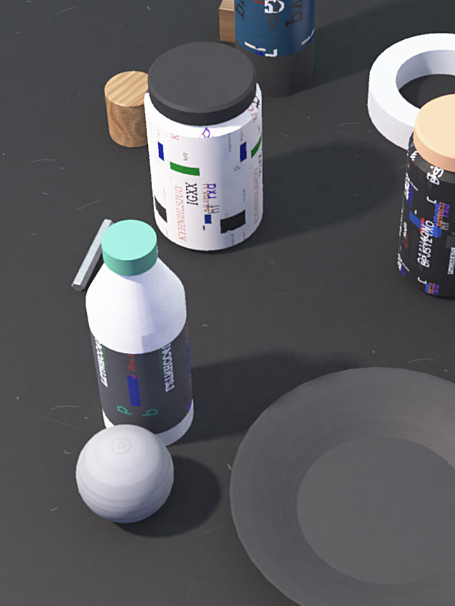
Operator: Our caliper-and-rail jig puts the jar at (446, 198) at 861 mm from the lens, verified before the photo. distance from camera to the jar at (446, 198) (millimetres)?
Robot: 861
